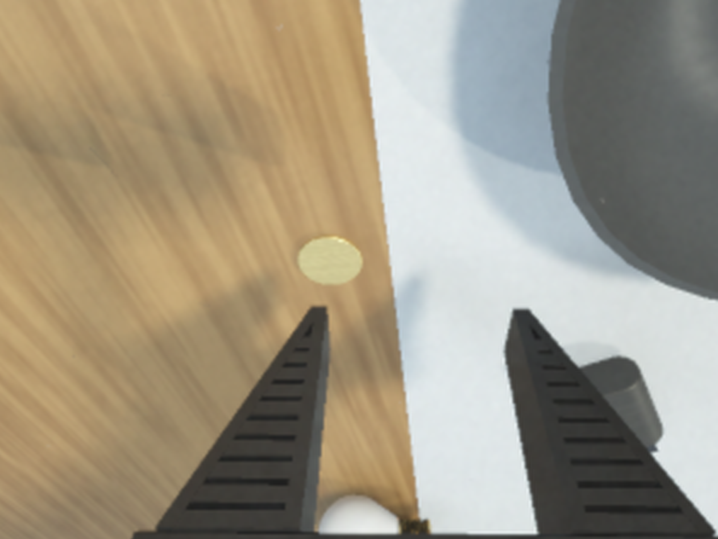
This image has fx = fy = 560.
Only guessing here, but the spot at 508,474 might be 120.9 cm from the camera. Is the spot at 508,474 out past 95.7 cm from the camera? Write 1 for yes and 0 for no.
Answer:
0
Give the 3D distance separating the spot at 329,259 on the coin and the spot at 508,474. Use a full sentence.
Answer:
In the real scene, the spot at 329,259 on the coin and the spot at 508,474 are separated by 17.3 cm, point to point.
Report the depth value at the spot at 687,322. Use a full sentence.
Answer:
The distance from the camera to the spot at 687,322 is 21 cm.
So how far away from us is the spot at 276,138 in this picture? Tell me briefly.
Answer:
The spot at 276,138 sits 15.8 cm from the camera.
